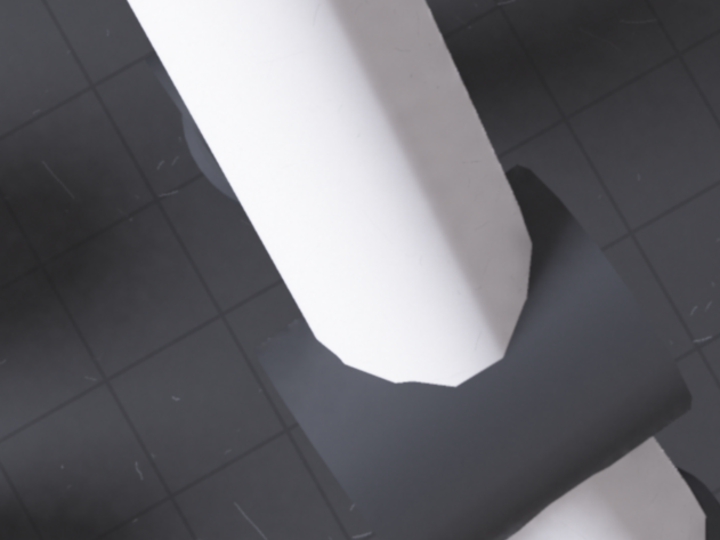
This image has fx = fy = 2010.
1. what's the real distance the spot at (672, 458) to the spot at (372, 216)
About 48.5 centimetres
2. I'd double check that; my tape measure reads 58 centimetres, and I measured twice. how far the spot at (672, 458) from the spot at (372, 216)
58 centimetres
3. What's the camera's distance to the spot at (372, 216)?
About 44.2 centimetres
